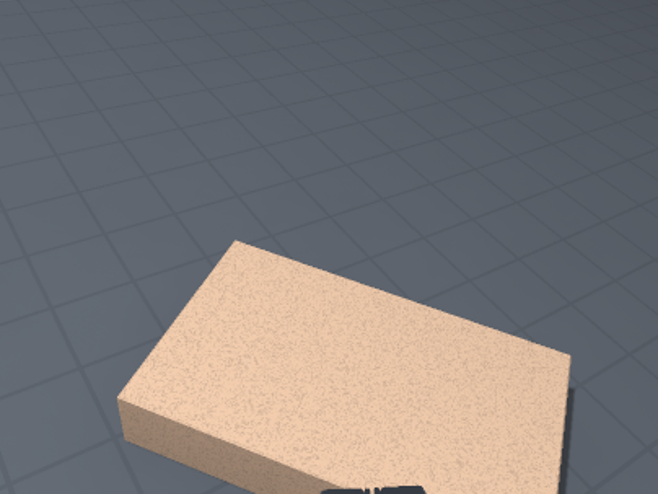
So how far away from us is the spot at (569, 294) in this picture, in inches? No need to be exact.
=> 13
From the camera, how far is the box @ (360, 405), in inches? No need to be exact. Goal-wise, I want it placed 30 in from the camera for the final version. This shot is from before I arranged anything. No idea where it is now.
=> 9
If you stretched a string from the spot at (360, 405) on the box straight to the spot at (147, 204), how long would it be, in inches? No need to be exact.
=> 7
